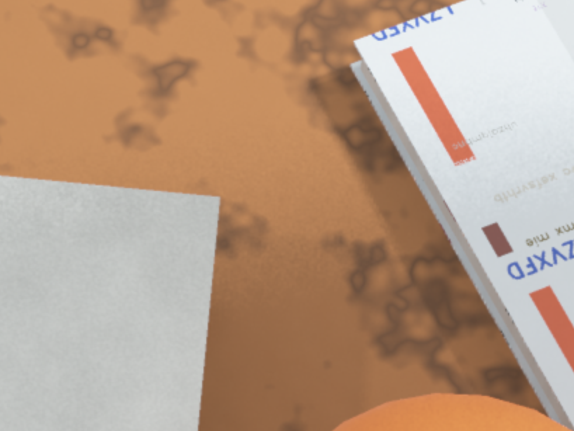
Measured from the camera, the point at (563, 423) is 32.6 in away.
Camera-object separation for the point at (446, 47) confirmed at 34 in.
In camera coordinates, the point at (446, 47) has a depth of 34 in.
